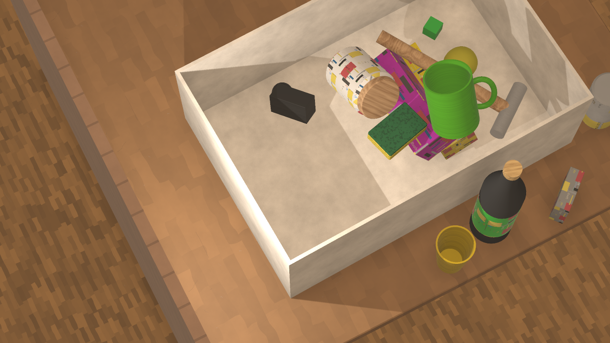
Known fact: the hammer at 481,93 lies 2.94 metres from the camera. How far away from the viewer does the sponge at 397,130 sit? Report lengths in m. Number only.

2.86

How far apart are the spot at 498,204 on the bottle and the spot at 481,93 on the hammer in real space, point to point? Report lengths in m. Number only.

0.29

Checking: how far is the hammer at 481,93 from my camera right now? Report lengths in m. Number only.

2.94

